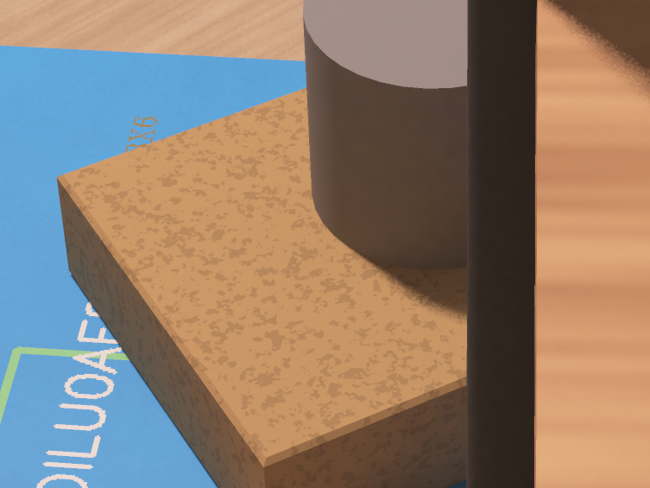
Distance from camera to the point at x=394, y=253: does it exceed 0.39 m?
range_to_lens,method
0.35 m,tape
nope
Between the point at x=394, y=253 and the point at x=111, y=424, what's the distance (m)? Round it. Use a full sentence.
The direct distance between the point at x=394, y=253 and the point at x=111, y=424 works out to 0.04 m.
